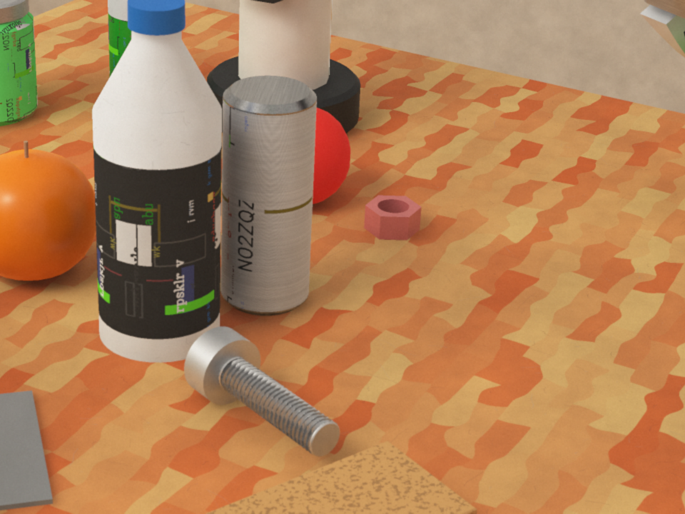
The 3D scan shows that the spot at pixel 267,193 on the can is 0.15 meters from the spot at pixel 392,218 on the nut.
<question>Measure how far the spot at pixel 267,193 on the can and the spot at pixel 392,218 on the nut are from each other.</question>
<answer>0.15 meters.</answer>
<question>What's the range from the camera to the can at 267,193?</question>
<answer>0.851 meters.</answer>
